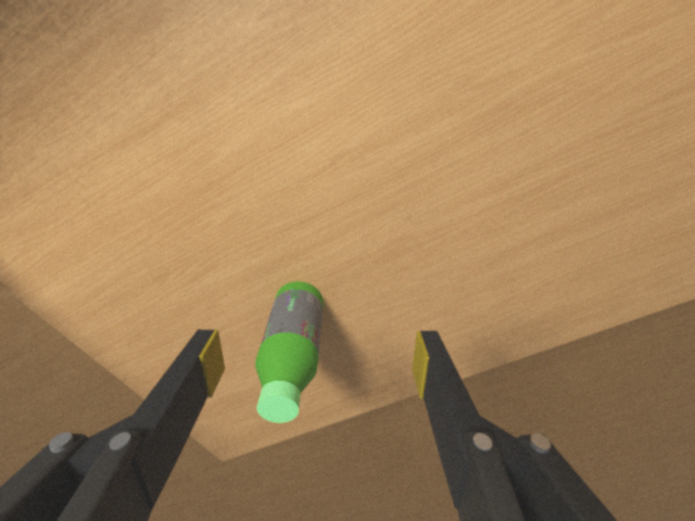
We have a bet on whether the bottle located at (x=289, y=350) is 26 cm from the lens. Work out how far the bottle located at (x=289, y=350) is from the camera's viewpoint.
~25.7 cm
